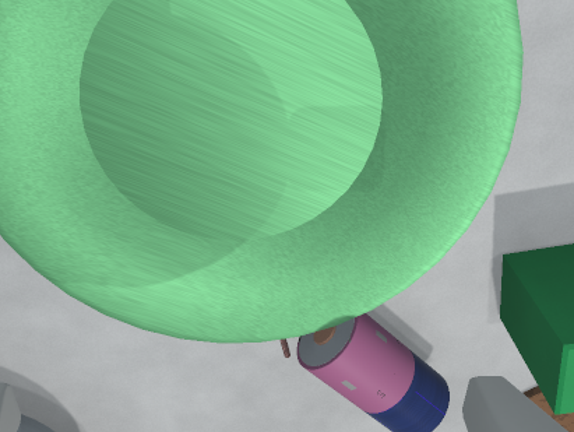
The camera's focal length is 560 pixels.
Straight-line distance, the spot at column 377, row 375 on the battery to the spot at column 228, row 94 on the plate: 12.1 centimetres.
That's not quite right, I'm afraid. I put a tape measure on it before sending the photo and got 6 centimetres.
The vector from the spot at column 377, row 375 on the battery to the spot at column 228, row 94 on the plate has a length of 6 centimetres.
